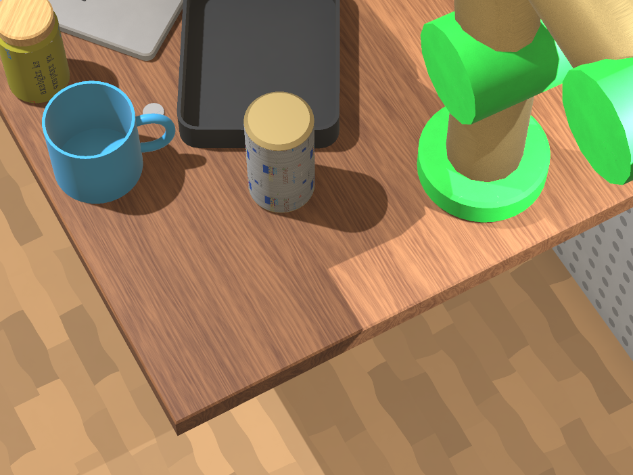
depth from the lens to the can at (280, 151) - 5.2 ft.
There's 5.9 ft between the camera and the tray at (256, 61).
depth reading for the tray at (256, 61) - 5.9 ft.
